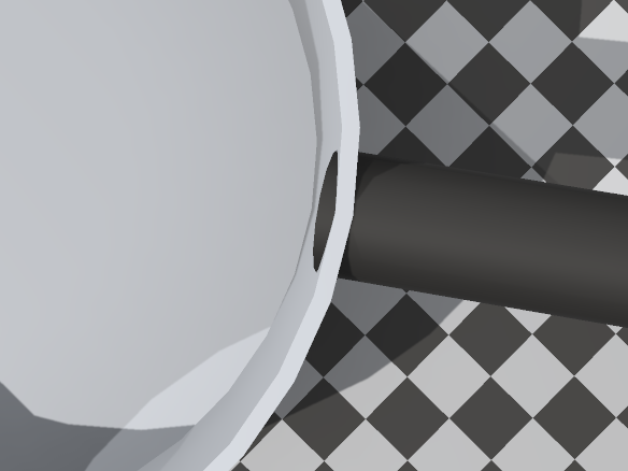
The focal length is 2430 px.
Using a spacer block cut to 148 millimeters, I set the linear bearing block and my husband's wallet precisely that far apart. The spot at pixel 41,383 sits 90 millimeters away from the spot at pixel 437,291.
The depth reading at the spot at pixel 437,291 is 321 millimeters.
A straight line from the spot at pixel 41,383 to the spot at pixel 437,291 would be 90 millimeters long.
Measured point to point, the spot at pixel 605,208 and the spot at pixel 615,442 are 86 millimeters apart.
